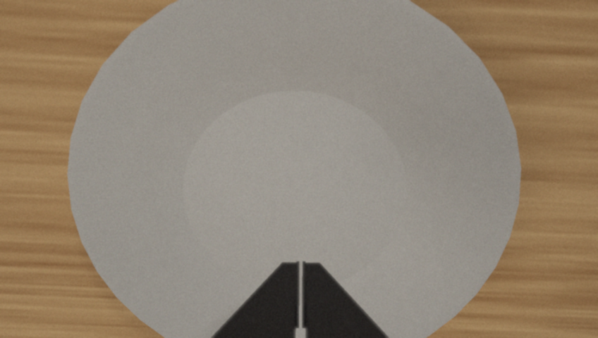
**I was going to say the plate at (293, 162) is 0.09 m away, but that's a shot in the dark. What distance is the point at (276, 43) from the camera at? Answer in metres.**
0.12

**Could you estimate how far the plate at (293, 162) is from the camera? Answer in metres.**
0.14

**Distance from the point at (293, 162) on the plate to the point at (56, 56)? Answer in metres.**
0.1

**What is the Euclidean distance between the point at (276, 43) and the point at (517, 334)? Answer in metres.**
0.2

